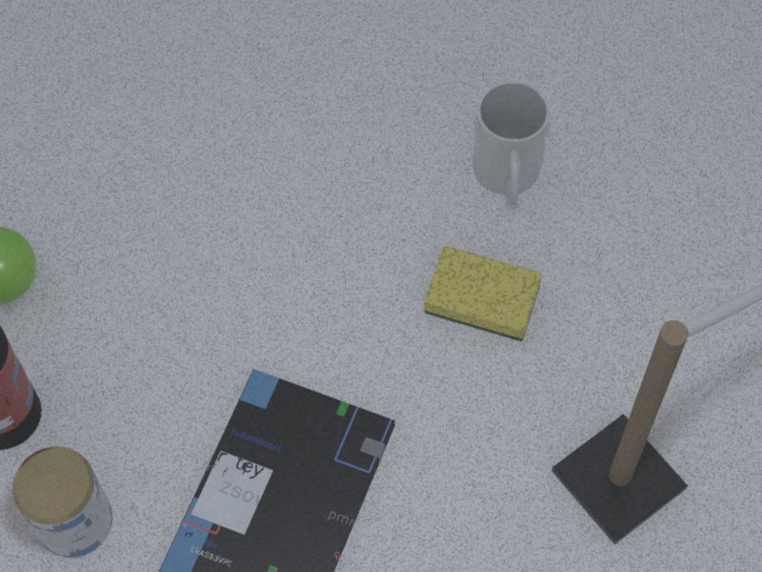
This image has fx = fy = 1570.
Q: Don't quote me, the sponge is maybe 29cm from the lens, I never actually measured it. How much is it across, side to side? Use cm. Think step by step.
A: Distance ≈ 159.2 cm
Edge pixels: (472, 327), (492, 259)
Apparent size = √((492 - 472)² + (327 - 259)²) = 71 px
True size = distance × apparent size / focal length = 159.2 × 71 / 1570 = 7.2 cm
